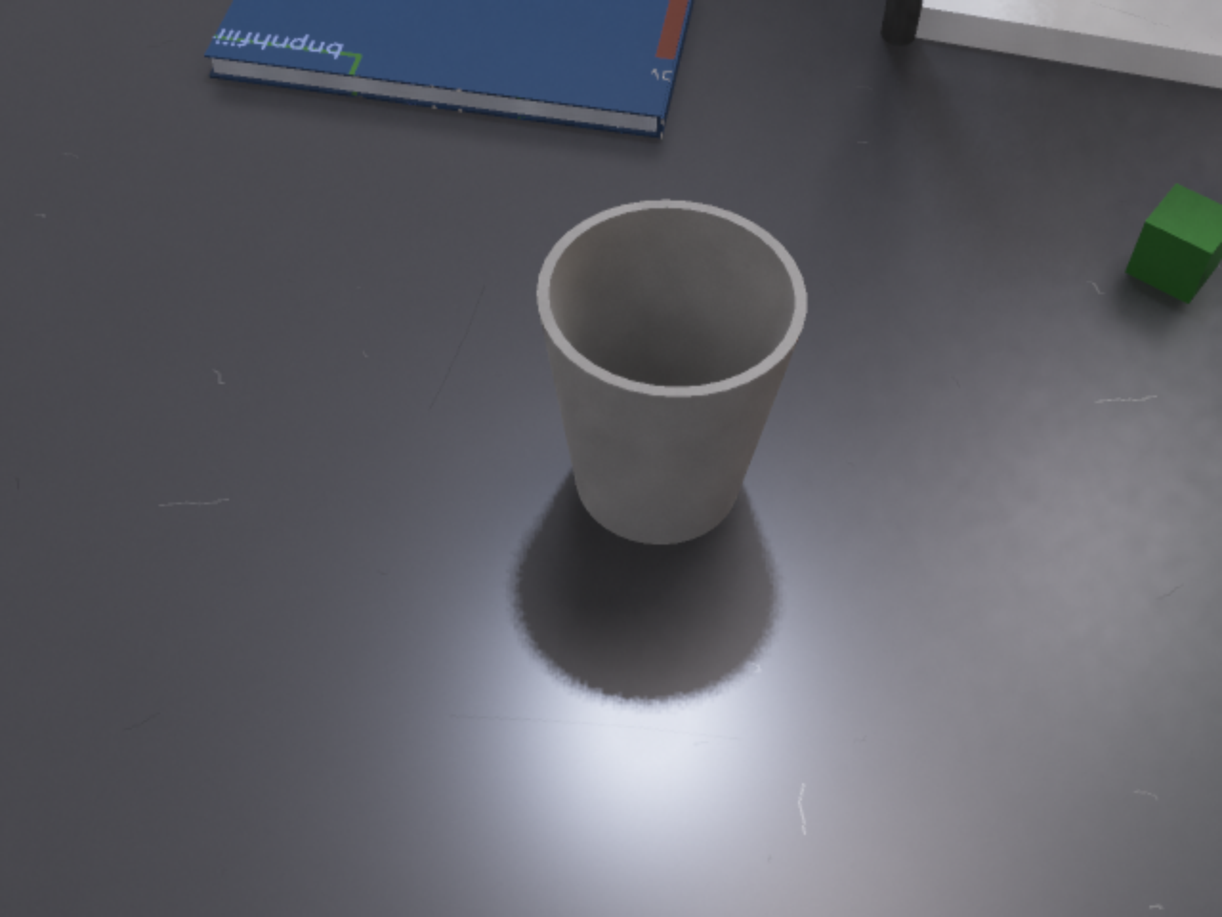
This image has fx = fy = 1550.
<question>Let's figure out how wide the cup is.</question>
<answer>2.4in</answer>
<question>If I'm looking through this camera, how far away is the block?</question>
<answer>19.2in</answer>
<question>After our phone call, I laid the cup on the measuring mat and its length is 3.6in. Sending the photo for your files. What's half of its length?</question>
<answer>1.8in</answer>
